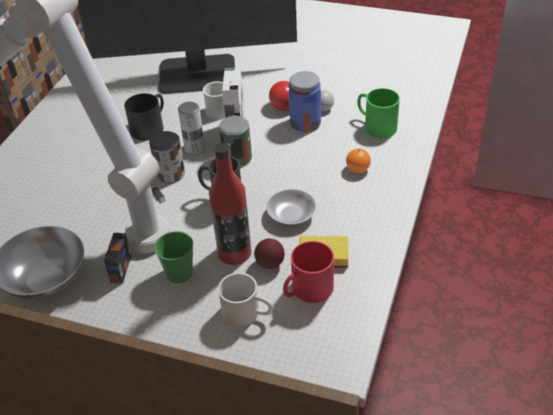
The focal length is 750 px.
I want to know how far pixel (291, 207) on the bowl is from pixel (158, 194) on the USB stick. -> 32 centimeters.
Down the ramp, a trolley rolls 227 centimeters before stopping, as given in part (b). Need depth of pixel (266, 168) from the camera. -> 187 centimeters.
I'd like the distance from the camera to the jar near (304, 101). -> 189 centimeters.
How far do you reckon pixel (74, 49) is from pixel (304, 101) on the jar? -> 67 centimeters.
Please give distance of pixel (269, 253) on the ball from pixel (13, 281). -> 56 centimeters.
